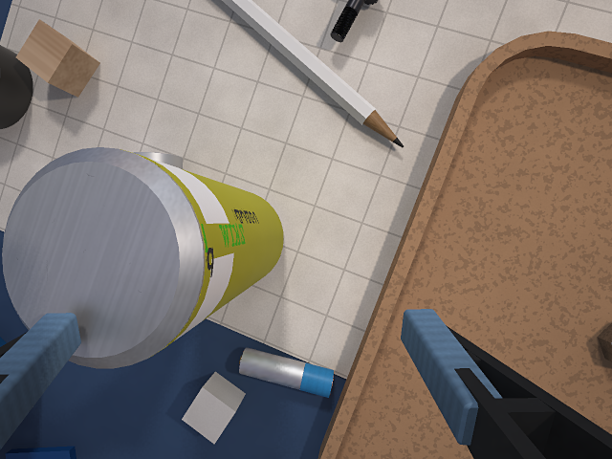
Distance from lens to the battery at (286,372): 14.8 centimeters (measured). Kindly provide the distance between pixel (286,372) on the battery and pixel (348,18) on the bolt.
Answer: 13.6 centimeters
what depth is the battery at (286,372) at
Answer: 14.8 centimeters
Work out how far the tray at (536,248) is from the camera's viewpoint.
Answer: 14.7 centimeters
